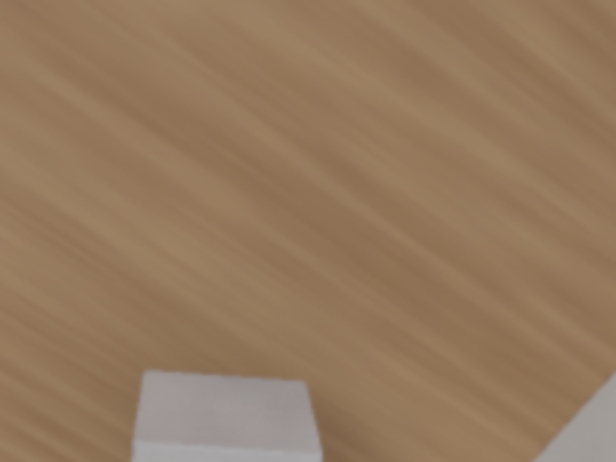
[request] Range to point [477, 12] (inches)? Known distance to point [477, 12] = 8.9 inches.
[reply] I'll go with the given 8.9 inches.
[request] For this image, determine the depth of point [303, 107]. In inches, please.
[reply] 8.9 inches.
